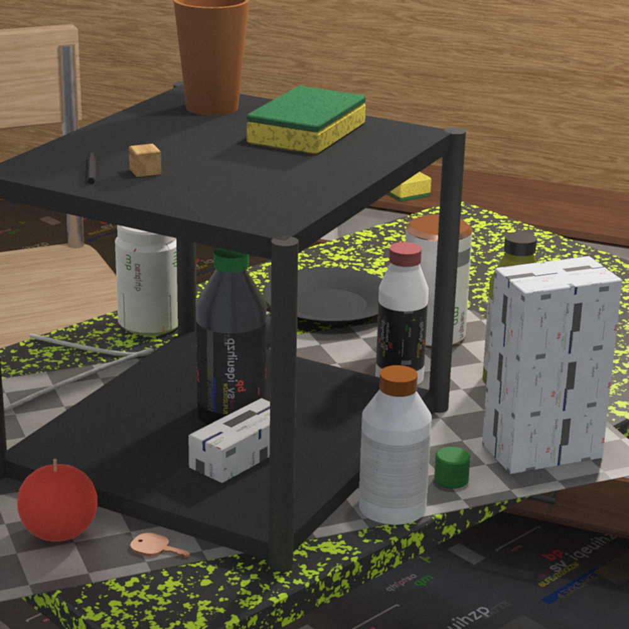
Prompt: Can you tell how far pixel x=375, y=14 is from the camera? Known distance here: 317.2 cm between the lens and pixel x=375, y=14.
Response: 317.2 cm, as you mentioned.

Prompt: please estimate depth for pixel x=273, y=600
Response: The depth is 100 cm.

